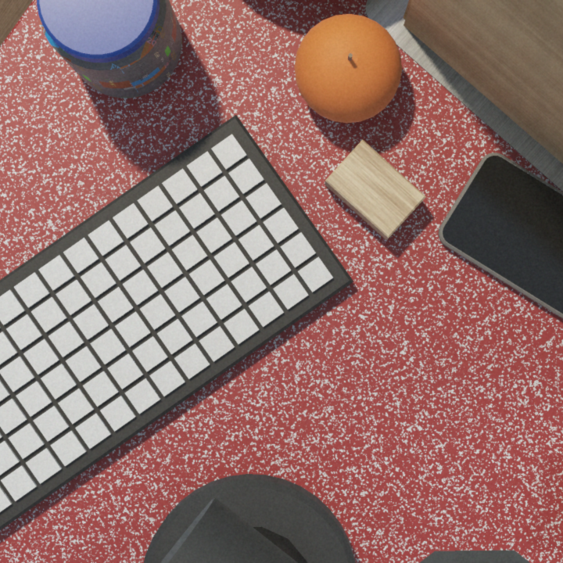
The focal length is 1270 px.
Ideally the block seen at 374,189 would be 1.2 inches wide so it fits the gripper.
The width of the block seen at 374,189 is 1.4 inches.
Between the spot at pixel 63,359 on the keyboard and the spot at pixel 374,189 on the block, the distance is 8.8 inches.
